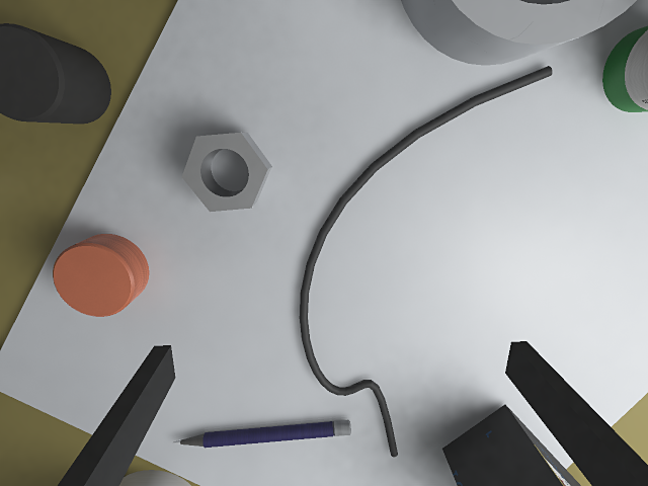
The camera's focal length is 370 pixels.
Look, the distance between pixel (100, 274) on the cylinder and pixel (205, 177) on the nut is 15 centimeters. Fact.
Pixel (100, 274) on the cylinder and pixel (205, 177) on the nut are 15 centimeters apart.
